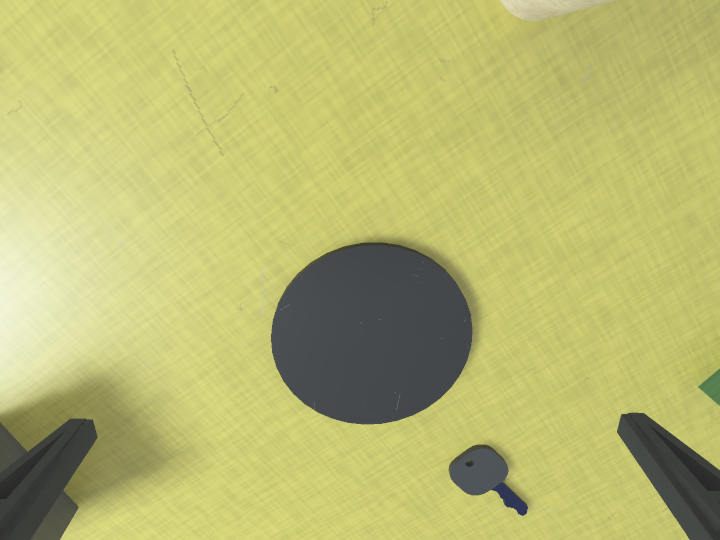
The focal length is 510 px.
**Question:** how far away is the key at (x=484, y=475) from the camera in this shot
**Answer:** Roughly 24.5 centimetres.

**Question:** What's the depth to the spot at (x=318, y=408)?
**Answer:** About 22.5 centimetres.

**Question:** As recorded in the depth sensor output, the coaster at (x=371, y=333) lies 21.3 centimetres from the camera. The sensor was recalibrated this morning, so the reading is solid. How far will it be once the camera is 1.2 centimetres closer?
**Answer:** It works out to 20.1 centimetres.

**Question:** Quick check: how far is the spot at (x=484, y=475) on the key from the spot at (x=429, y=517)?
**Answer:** Straight line: 3.8 centimetres.

